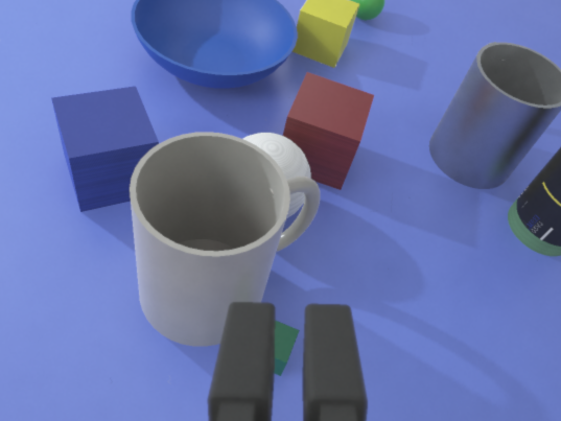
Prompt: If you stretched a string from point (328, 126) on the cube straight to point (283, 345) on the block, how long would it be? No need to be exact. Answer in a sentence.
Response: They're about 17 centimetres apart.

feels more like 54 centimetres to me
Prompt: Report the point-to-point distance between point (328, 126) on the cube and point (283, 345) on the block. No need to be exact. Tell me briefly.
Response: Straight line: 17 centimetres.

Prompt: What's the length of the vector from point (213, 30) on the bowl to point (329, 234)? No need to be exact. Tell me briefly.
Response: Somewhere around 26 centimetres.

